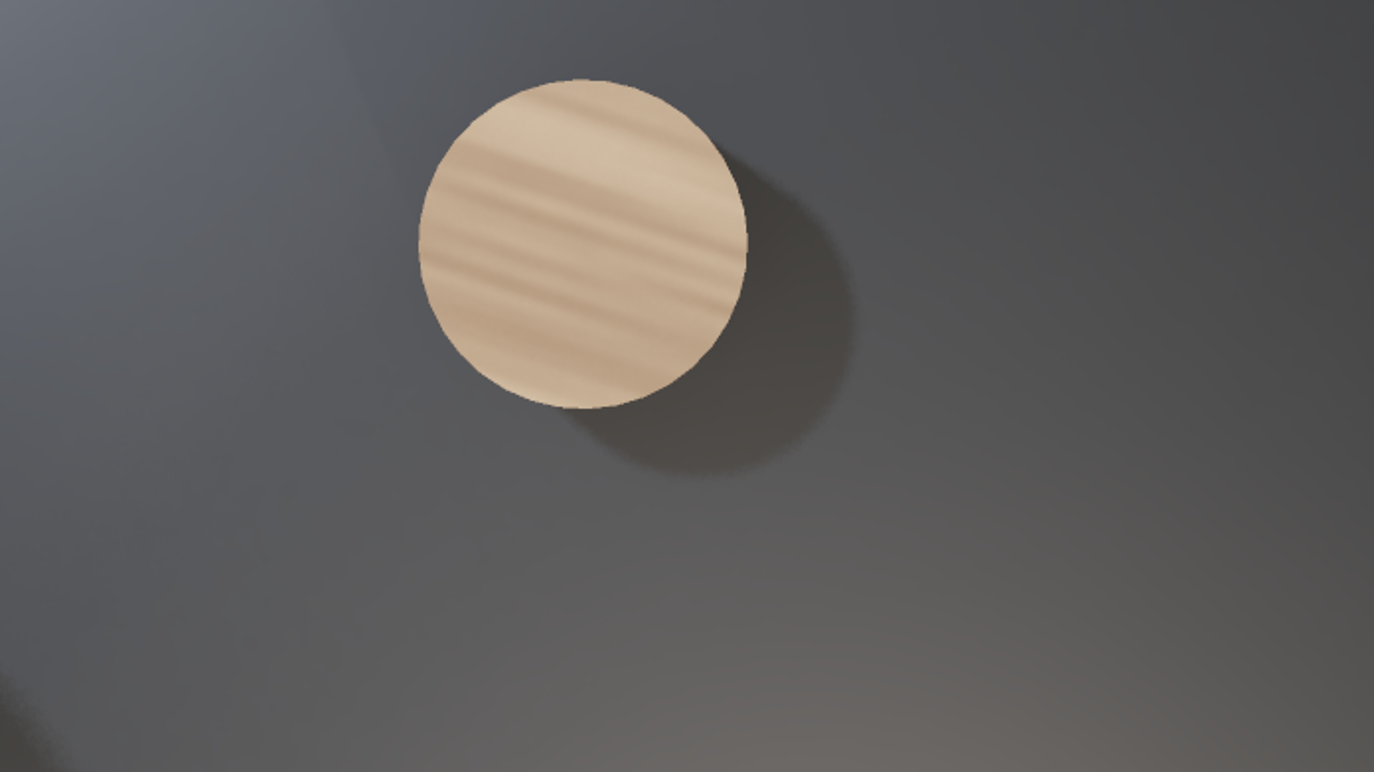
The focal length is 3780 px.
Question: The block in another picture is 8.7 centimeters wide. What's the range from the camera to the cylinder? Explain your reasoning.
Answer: Actual size ≈ 3.9 cm
Edges: (436, 317), (729, 170)
Size in pixels = √((729 − 436)² + (317 − 170)²) = 328 px
Distance = focal length × actual size ÷ size in pixels = 3780 × 3.9 ÷ 328 = 44.9 cm
